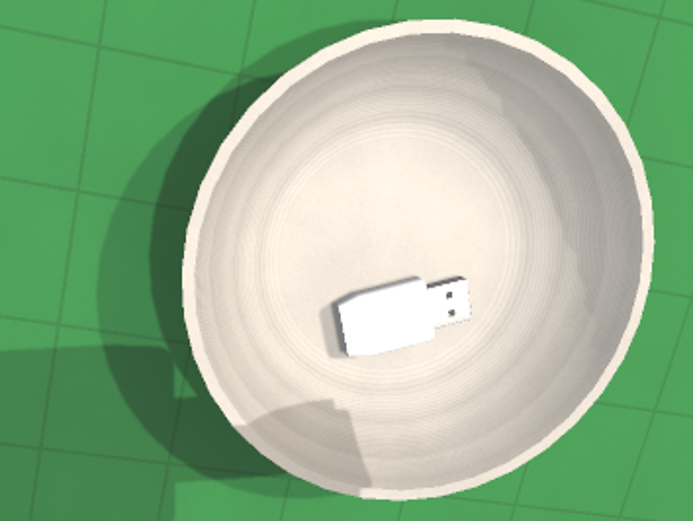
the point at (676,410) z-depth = 30 centimetres
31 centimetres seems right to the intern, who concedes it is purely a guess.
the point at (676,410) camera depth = 30 centimetres
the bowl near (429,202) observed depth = 26 centimetres
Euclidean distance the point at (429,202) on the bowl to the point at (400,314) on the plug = 3 centimetres
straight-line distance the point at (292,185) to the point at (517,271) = 7 centimetres
